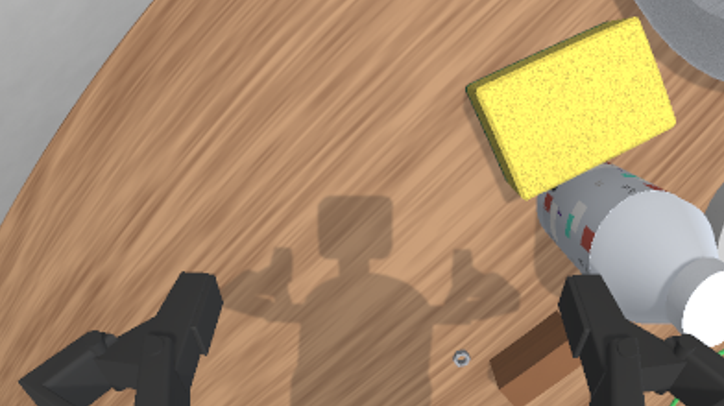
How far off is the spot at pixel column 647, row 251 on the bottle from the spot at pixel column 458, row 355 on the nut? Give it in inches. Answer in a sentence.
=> In the real scene, the spot at pixel column 458, row 355 on the nut and the spot at pixel column 647, row 251 on the bottle are separated by 6.6 in, point to point.
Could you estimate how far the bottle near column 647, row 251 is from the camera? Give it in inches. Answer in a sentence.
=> The distance from the camera to the bottle near column 647, row 251 is 6.8 in.
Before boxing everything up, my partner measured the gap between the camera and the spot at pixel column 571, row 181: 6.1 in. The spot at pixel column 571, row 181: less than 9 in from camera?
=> yes
